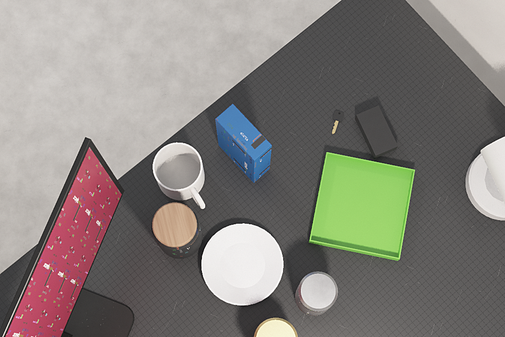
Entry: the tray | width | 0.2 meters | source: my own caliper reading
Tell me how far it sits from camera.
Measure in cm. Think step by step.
Real span ≈ 20.0 cm (given)
Endpoints: (317, 197), (406, 215)
Span in the image = sqrt((406 - 317)^2 + (215 - 197)^2) = 91 px
Focal length ≈ 950 px
Depth = focal length * real span / span in the image = 950 * 20.0 / 91 = 208.8 cm
